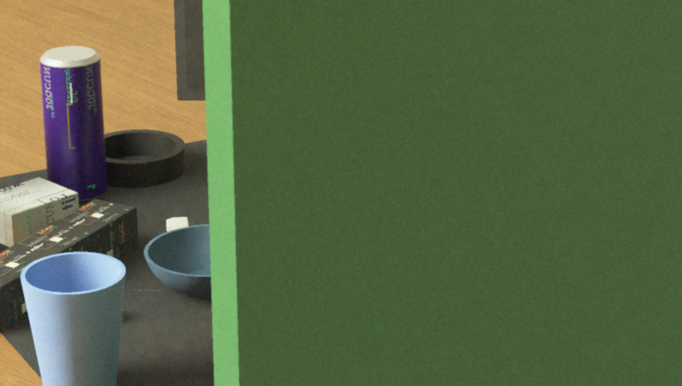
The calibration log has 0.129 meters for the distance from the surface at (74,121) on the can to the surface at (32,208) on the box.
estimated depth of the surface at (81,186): 2.094 meters
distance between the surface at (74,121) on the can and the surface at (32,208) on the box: 0.129 meters
